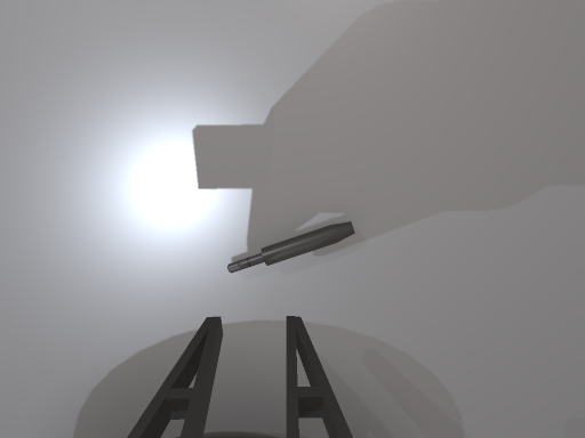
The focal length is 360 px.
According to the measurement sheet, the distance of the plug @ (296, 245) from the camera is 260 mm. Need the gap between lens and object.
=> 260 mm.
